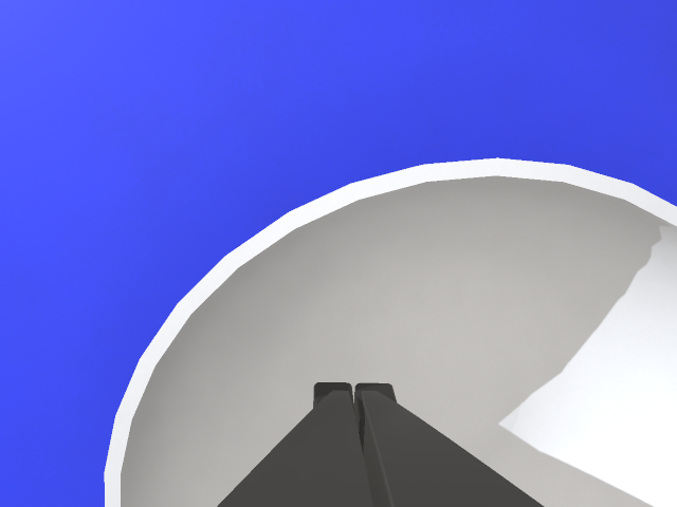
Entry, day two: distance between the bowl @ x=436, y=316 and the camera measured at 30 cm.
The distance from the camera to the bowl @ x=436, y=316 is 30 cm.
